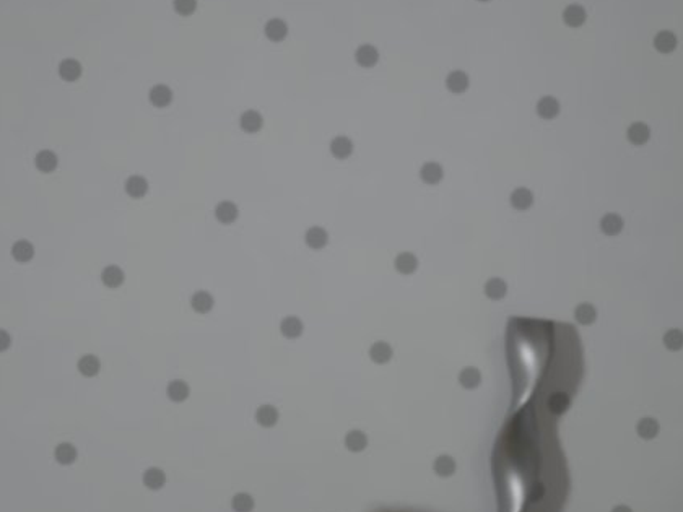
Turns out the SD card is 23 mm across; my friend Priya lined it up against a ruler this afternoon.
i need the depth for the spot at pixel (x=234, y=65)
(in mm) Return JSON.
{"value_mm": 125}

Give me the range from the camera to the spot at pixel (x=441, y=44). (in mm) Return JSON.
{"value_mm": 119}

